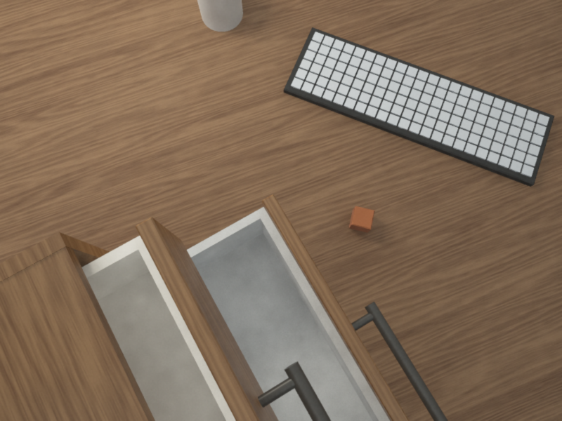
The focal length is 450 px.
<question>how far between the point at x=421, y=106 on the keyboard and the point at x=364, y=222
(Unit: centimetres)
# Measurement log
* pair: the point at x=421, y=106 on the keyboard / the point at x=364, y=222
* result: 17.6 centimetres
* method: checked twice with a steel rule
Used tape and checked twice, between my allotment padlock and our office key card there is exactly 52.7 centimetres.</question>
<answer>17.6</answer>
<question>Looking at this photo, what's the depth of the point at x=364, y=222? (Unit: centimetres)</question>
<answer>53.6</answer>
